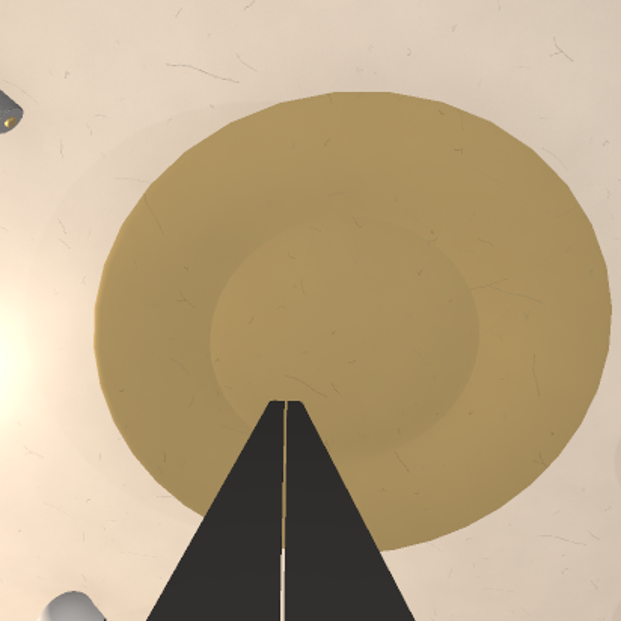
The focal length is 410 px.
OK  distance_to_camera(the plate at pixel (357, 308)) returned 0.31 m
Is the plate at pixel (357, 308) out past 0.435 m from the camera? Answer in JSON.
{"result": false}
